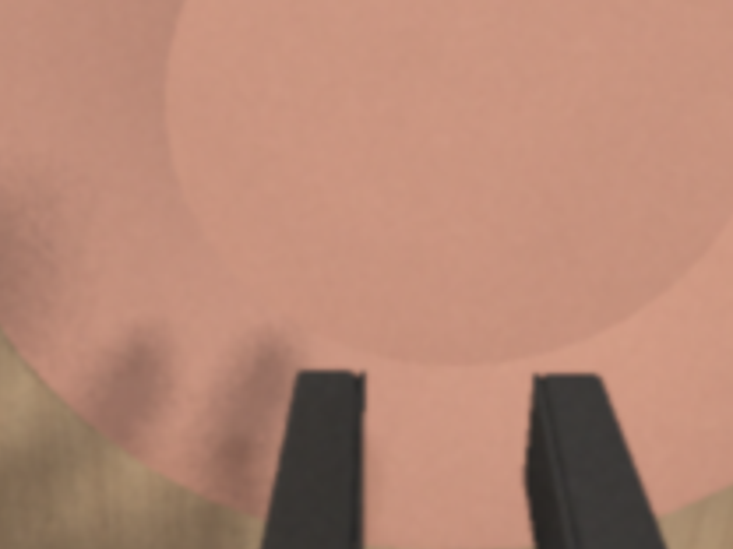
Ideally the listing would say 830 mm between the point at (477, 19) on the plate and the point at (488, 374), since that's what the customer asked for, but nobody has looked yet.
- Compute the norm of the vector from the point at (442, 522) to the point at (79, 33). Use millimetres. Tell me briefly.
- The distance is about 150 mm.
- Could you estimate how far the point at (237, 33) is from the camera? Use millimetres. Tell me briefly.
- 229 mm.
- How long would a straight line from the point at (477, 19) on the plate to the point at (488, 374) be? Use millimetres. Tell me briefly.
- ~91 mm
